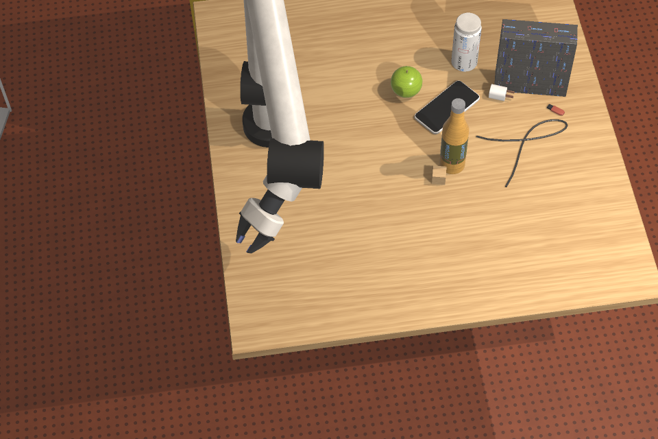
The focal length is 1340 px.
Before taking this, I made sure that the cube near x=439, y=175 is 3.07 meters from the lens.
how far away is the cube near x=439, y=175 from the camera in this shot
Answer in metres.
3.07
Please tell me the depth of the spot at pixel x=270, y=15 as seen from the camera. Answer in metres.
2.76
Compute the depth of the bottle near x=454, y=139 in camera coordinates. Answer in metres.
2.99
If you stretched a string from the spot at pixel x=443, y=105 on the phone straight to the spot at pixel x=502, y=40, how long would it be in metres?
0.23
